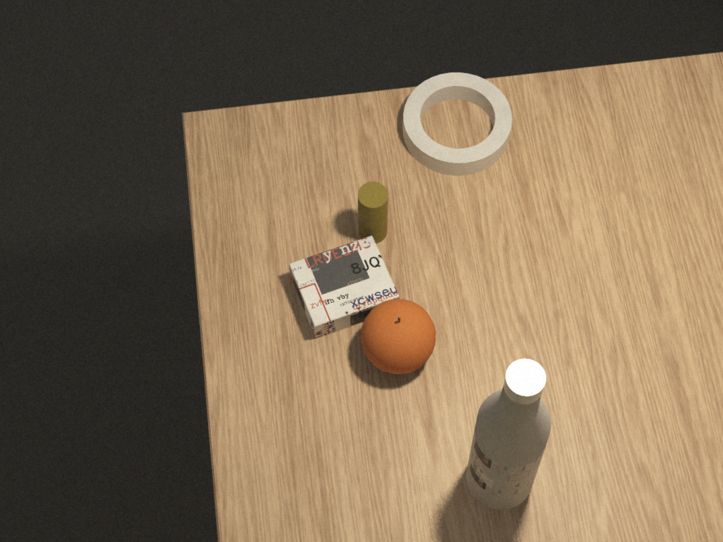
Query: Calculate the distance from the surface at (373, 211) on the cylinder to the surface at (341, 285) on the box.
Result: 7.6 cm.
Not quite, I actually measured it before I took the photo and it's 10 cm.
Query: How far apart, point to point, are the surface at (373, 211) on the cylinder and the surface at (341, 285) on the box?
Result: 10 cm.
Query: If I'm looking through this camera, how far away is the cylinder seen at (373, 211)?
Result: 165.6 cm.
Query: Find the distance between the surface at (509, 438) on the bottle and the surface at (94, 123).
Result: 197.5 cm.
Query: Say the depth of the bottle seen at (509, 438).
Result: 138.7 cm.
